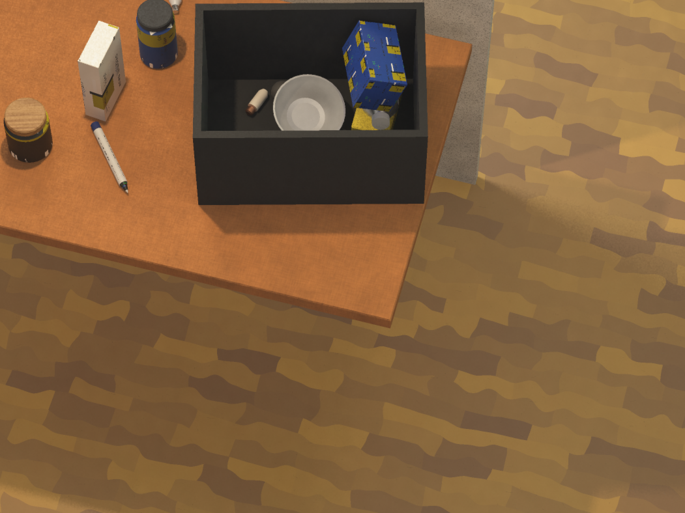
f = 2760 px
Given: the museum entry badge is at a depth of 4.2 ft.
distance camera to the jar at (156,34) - 15.3 ft
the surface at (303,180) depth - 15 ft
